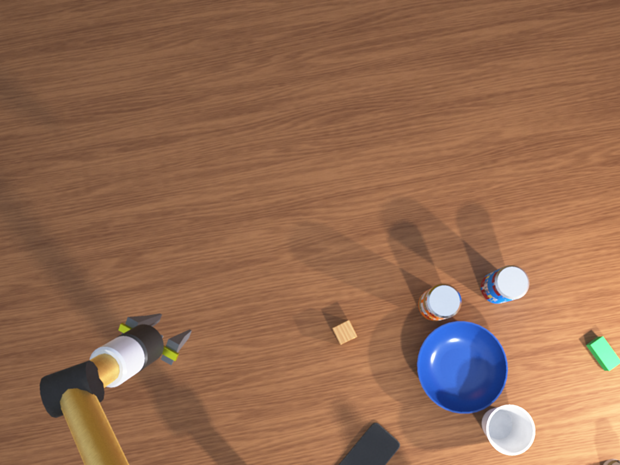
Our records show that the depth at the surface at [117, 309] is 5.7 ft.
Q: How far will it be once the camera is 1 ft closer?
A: 4.7 ft
